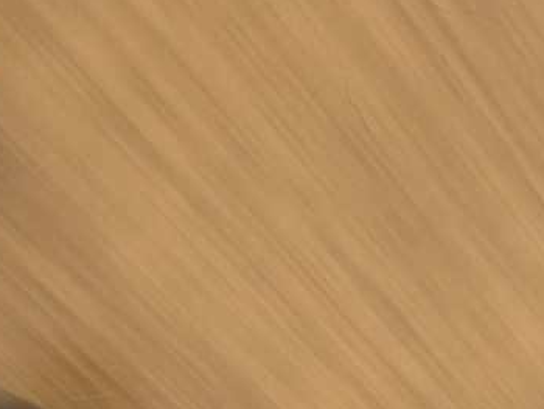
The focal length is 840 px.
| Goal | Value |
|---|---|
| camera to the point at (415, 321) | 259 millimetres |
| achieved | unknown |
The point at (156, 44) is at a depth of 177 millimetres.
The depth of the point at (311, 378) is 209 millimetres.
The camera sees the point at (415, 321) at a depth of 203 millimetres.
